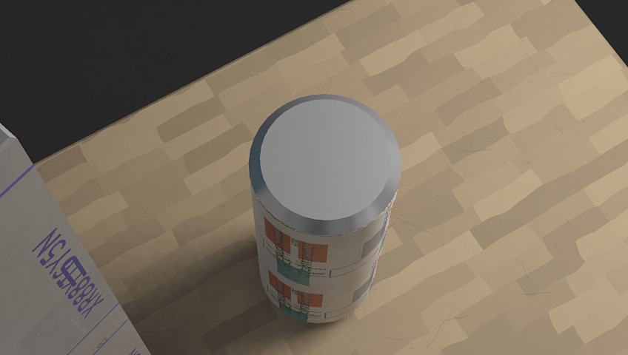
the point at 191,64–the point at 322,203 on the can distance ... 38.7 in
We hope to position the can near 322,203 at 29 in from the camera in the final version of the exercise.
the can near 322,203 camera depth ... 13.7 in
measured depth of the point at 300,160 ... 13.9 in
